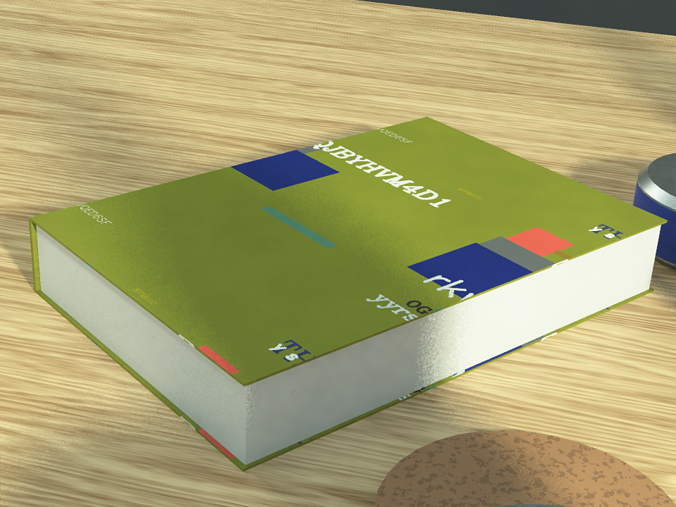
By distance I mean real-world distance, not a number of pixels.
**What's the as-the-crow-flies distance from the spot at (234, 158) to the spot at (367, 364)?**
10 inches.

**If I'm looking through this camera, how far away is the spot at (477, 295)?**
17.7 inches.

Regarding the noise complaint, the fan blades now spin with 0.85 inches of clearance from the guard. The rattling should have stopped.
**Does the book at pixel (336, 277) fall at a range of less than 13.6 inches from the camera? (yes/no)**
No.

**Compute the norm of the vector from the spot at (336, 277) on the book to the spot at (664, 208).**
7 inches.

